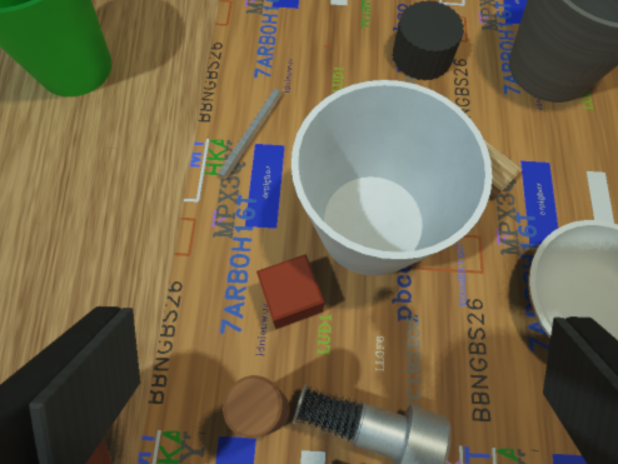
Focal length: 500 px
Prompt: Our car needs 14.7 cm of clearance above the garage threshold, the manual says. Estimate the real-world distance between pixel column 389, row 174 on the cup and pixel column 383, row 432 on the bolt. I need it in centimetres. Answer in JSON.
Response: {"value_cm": 14.1}

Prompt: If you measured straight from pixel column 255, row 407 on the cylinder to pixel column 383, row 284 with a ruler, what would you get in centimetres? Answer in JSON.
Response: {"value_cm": 11.8}

